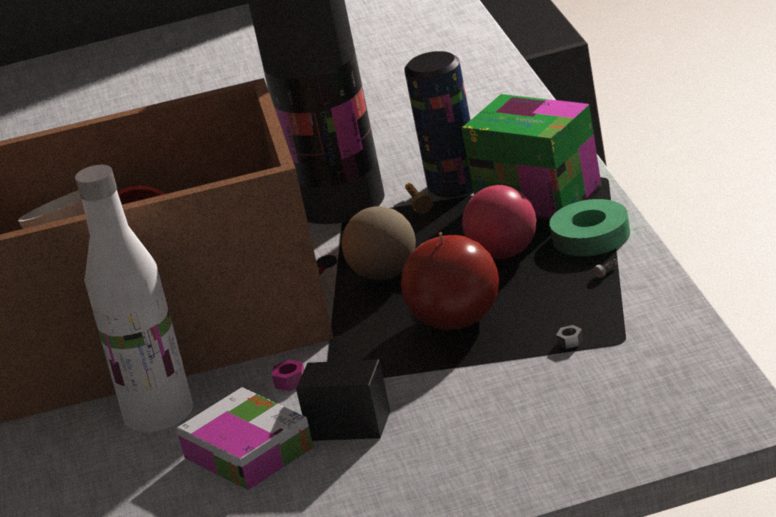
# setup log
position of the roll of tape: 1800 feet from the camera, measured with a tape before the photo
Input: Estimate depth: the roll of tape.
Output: 1800 feet can't be right. It looks like about 7 feet.
